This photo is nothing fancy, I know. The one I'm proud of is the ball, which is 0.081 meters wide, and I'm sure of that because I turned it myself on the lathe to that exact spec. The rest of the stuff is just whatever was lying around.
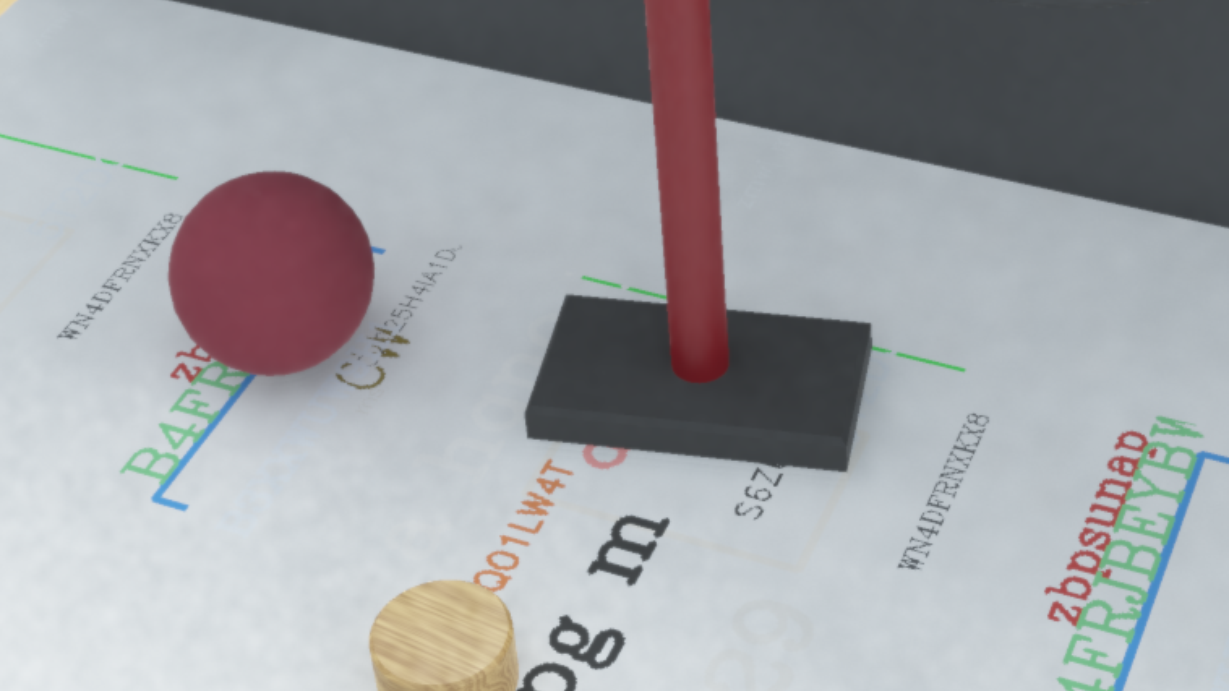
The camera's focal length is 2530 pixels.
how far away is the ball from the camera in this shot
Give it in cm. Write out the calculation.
Real size ≈ 8.1 cm (from the question)
Edge pixels: (179, 227), (362, 319)
Apparent size = √((362 − 179)² + (319 − 227)²) = 205 px
Distance from the camera = focal length × real size / apparent size = 2530 × 8.1 / 205 = 100.0 cm
